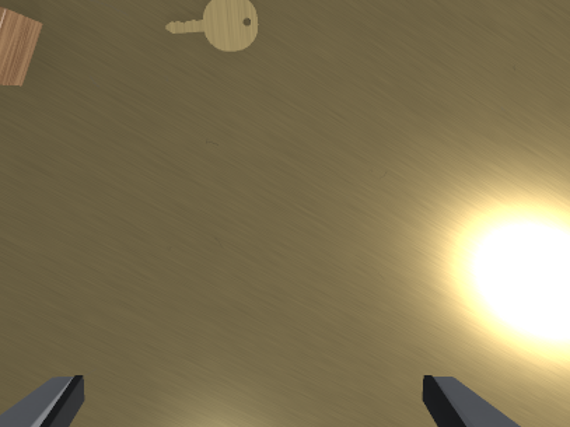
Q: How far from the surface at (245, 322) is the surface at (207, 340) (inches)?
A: Roughly 0.9 inches in a straight line.
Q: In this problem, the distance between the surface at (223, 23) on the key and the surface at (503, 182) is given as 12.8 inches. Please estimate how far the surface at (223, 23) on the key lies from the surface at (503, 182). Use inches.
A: 12.8 inches, going by the figure you gave.
